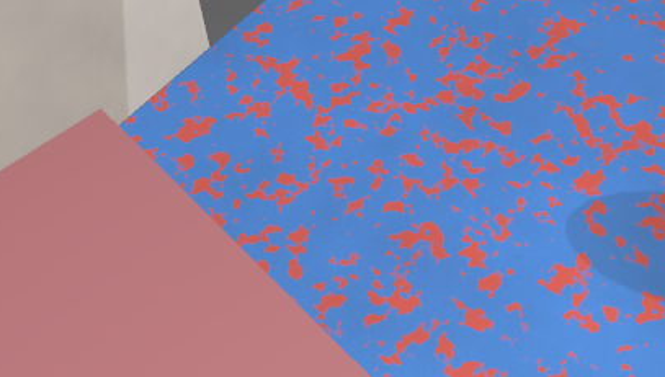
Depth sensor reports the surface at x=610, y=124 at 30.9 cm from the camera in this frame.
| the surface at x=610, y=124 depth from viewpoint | 30.9 cm |
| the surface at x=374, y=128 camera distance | 31.5 cm |
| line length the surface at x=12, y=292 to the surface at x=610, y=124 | 17.4 cm |
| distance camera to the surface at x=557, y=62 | 32.5 cm |
